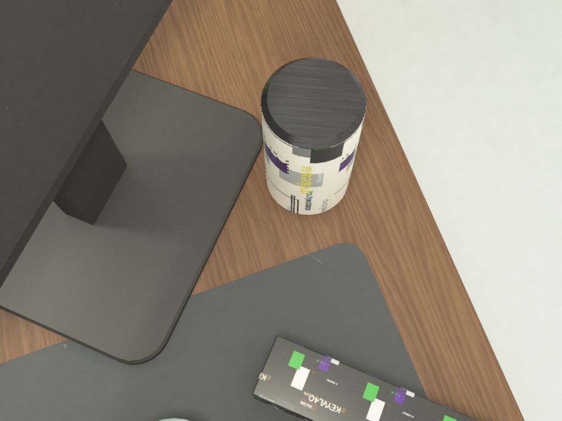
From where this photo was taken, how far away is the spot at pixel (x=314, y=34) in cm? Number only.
54.4
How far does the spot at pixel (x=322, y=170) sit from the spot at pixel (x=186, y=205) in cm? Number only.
12.5
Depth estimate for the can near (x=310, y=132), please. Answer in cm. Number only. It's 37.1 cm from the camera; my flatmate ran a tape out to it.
37.1
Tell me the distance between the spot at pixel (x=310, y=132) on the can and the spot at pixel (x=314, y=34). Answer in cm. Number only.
20.5
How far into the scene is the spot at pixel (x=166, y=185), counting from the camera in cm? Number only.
48
